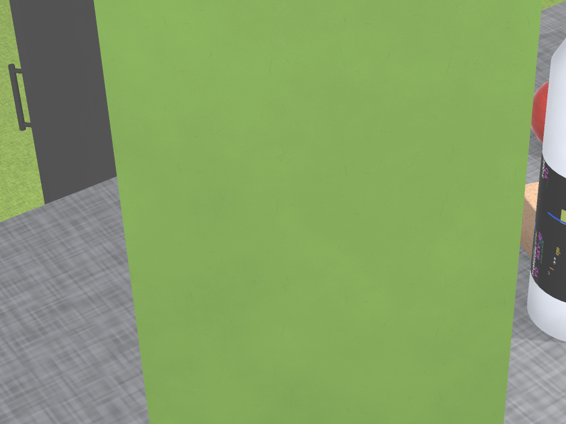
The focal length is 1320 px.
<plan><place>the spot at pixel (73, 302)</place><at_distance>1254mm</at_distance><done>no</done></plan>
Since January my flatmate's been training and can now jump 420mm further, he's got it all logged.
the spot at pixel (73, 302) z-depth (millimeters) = 1123
